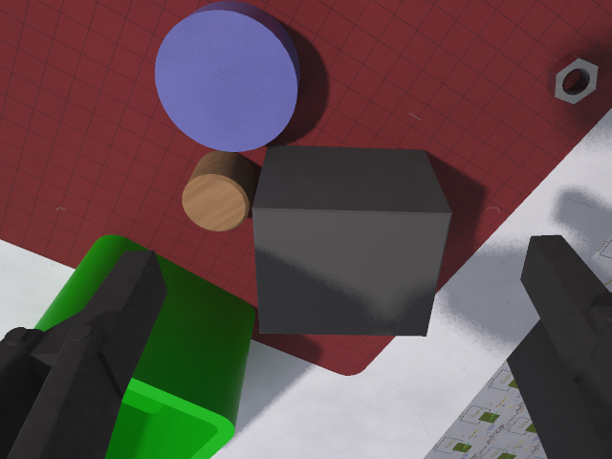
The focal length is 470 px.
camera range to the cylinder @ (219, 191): 194 mm
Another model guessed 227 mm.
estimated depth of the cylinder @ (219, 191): 194 mm
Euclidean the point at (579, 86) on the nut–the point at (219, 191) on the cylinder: 154 mm
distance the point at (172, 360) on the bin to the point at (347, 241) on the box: 96 mm
